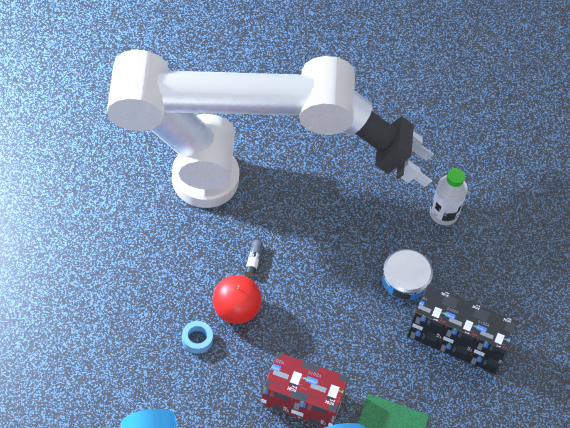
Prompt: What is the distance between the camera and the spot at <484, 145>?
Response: 2.61 m

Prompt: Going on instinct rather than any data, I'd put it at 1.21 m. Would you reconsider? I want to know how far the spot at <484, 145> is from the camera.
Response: 2.61 m

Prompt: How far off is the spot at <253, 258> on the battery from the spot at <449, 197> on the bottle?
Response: 0.35 m

